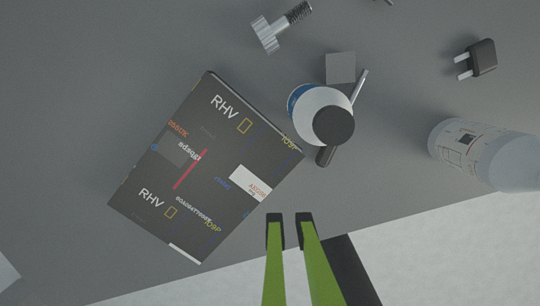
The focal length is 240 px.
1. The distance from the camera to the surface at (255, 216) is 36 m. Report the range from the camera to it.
Roughly 36 centimeters. The 36 m figure must have the wrong number or unit.
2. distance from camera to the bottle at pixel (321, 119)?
17.7 centimeters
